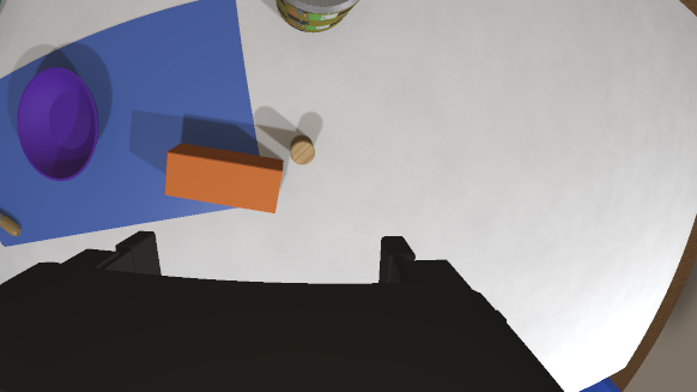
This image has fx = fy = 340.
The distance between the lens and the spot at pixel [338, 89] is 33.5 cm.
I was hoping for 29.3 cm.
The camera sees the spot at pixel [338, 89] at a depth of 33.5 cm.
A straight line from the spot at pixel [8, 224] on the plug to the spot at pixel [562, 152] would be 78.3 cm long.
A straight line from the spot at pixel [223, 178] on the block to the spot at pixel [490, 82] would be 31.4 cm long.
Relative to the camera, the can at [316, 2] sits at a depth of 20.6 cm.
